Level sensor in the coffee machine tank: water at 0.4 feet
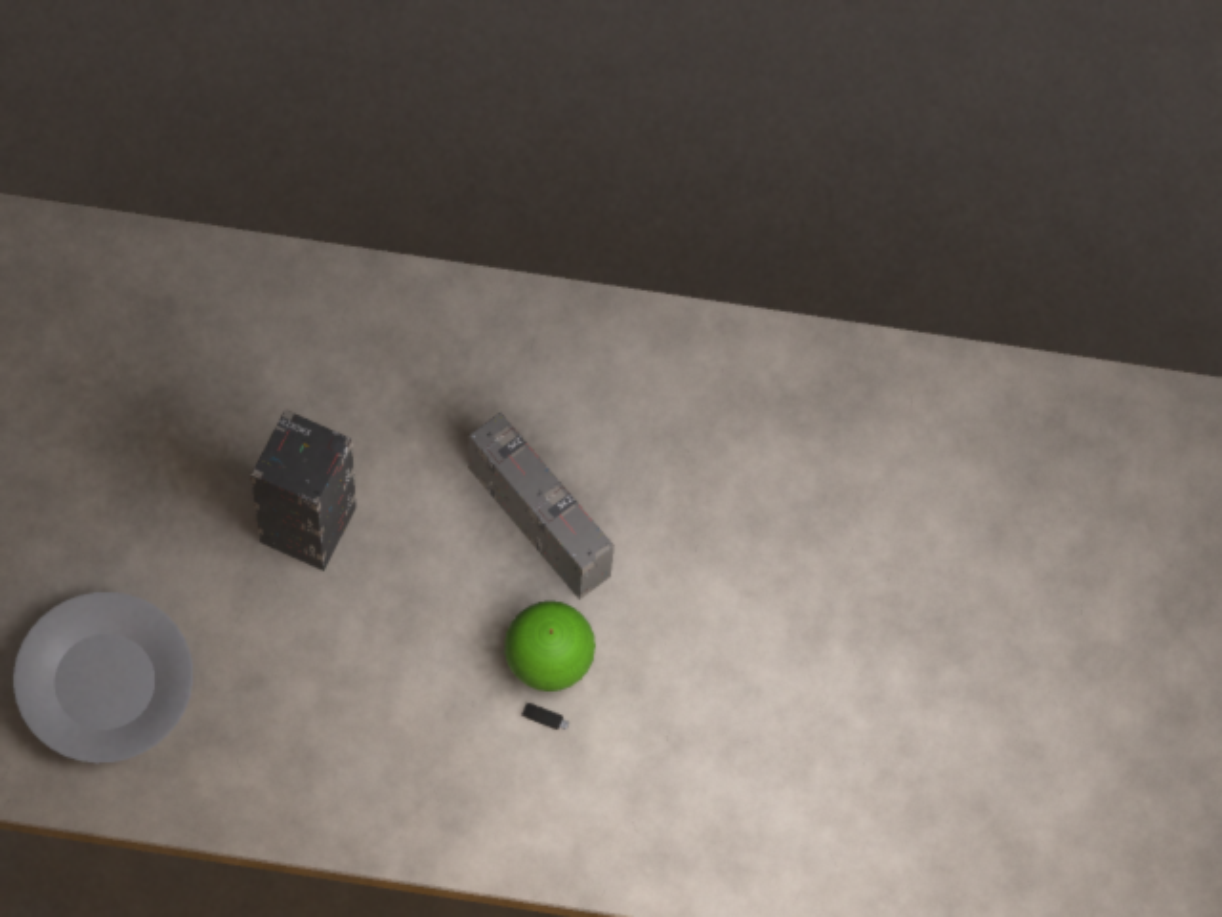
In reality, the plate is 0.5 feet wide.
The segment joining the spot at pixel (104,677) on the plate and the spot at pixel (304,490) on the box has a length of 0.9 feet.
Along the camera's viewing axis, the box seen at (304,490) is 11.3 feet out.
